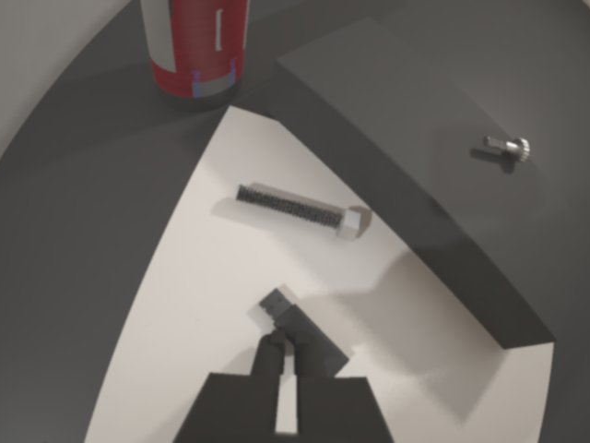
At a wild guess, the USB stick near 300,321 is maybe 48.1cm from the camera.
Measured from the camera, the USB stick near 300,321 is 16.1cm away.
